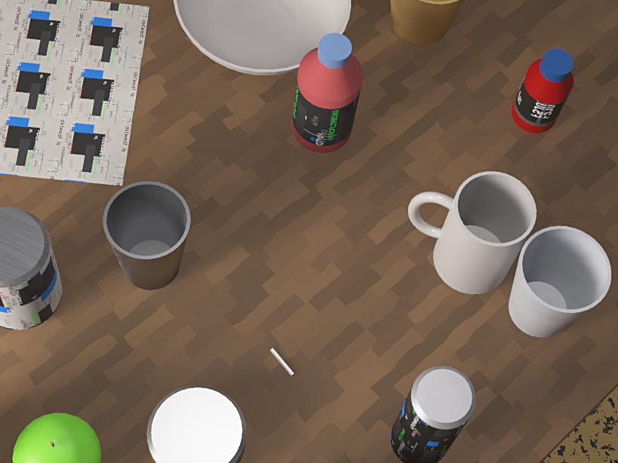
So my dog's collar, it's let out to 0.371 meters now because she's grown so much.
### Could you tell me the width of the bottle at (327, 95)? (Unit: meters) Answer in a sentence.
The physical width of the bottle at (327, 95) comes out to 0.06 meters.

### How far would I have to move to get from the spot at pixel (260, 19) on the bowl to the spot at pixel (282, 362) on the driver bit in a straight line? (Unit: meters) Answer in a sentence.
Going straight from the spot at pixel (260, 19) on the bowl to the spot at pixel (282, 362) on the driver bit covers 0.375 meters.

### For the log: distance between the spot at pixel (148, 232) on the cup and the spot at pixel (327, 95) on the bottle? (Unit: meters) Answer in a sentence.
The spot at pixel (148, 232) on the cup and the spot at pixel (327, 95) on the bottle are 0.211 meters apart.

